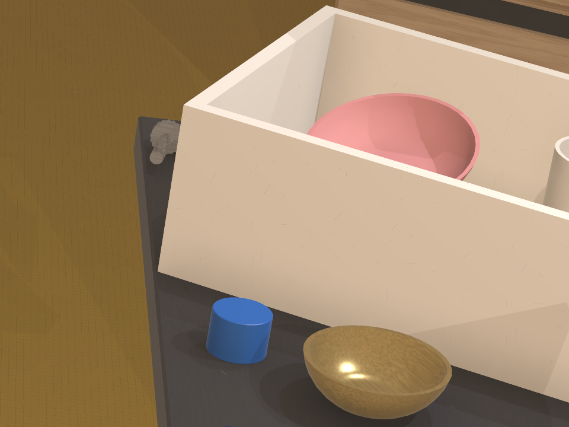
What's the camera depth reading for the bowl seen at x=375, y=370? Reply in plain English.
The range from the camera to the bowl seen at x=375, y=370 is 5.8 ft.

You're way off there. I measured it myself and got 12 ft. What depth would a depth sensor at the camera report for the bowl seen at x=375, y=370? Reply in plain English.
Measured from the camera, the bowl seen at x=375, y=370 is 12 ft away.

